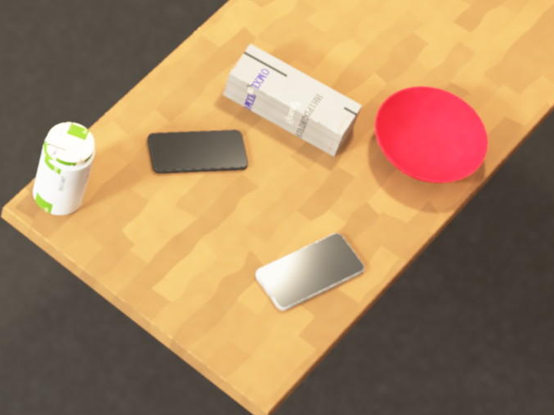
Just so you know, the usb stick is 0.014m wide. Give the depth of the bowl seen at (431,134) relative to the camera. 3.88m
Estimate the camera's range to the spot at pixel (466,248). 4.57m
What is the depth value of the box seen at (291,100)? 3.79m
